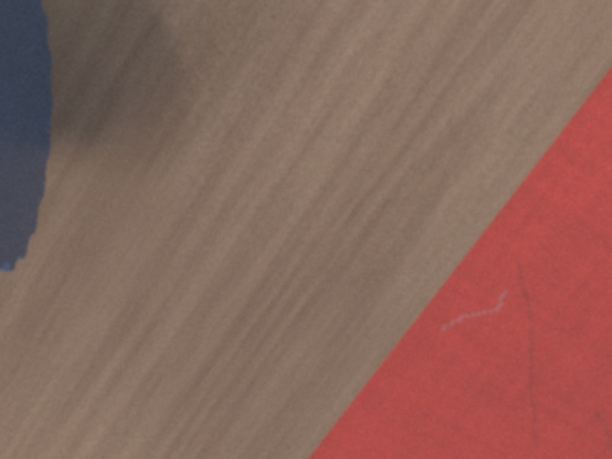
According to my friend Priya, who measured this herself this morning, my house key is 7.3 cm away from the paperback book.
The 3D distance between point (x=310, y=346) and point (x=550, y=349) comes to 3.8 cm.
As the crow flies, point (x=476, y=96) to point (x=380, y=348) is 4.3 cm.
